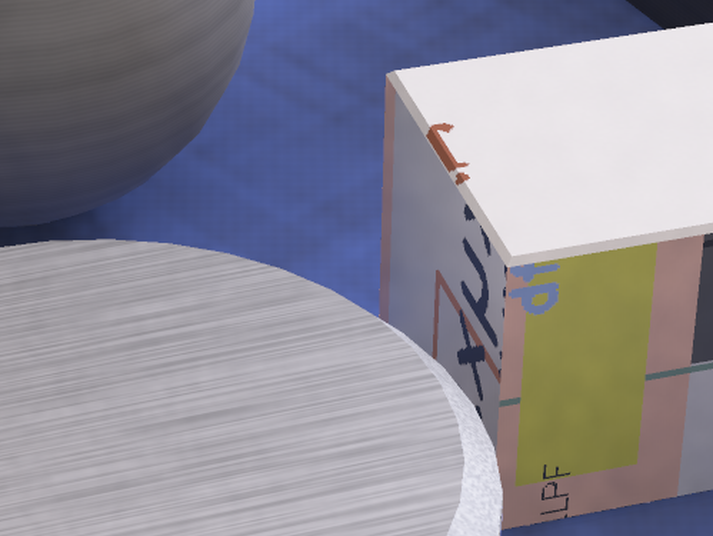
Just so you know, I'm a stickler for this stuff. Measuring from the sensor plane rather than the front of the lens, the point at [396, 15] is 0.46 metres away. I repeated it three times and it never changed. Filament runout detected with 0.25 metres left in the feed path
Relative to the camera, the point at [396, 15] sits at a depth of 0.46 metres.
